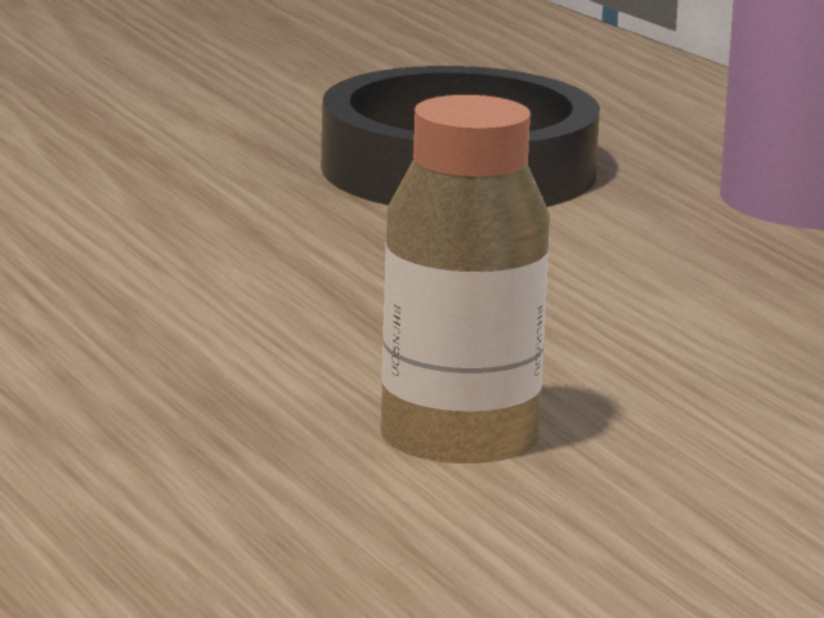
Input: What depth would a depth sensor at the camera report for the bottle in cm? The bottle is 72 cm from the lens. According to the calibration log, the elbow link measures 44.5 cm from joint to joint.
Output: 72 cm, going by the figure you gave.
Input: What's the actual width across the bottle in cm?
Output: 3.8 cm
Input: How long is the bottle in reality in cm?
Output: It's 8.7 cm long.
